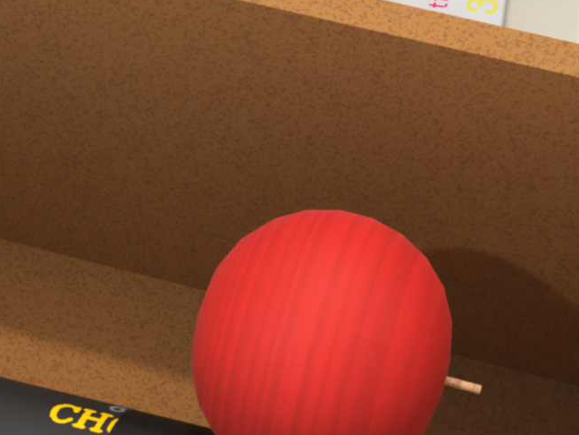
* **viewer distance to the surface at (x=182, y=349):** 0.619 m.
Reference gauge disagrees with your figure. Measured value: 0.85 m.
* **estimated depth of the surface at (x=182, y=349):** 0.85 m.
